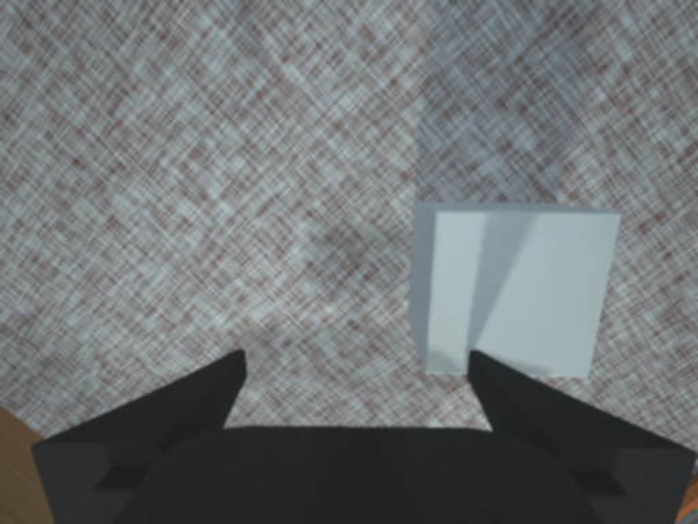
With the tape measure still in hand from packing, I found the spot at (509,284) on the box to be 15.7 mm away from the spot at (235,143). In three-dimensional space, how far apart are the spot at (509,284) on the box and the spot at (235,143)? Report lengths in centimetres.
I think there's been a mix-up: it looks like 15.7cm, not 15.7 mm.
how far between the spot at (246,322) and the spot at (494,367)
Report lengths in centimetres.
14.8cm.
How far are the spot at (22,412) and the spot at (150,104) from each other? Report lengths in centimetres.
23.7cm.
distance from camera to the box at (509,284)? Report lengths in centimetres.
13.2cm.
